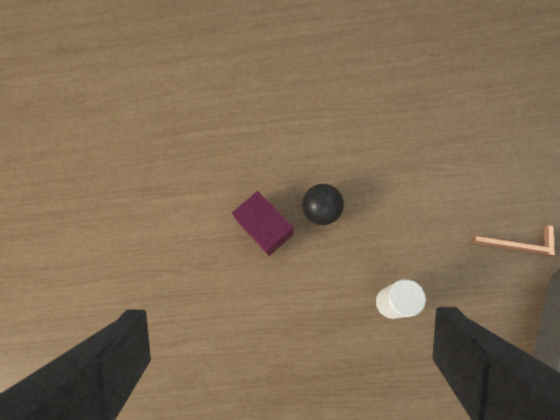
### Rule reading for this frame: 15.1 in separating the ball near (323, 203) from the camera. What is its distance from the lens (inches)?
15.1 in.

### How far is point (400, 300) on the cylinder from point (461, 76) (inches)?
Approx. 12.4 in.

